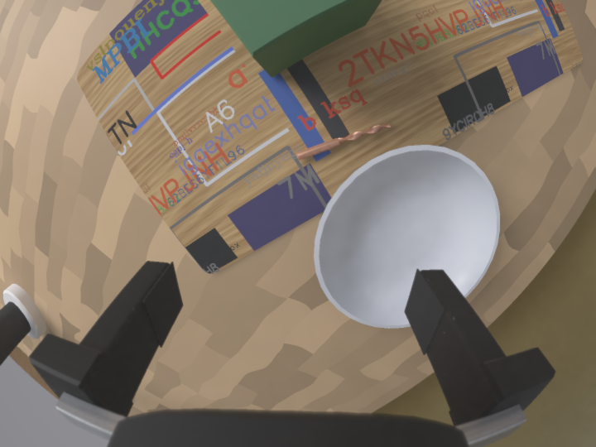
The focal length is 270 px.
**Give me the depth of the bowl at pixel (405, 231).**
17.7 centimetres.

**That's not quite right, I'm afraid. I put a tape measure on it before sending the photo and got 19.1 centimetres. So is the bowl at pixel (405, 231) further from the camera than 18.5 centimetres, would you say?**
Yes.

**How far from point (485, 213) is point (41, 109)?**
39.8 centimetres.

